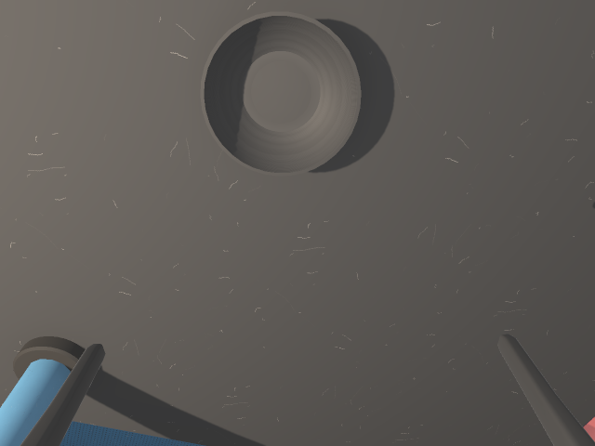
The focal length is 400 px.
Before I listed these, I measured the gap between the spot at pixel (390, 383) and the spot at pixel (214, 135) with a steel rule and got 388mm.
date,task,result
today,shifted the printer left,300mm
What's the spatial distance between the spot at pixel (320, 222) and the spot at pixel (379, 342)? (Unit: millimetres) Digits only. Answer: 182
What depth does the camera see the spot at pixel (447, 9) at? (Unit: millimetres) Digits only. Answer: 310
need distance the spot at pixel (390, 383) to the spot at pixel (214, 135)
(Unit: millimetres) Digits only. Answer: 388
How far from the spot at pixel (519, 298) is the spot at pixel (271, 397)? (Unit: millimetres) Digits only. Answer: 325
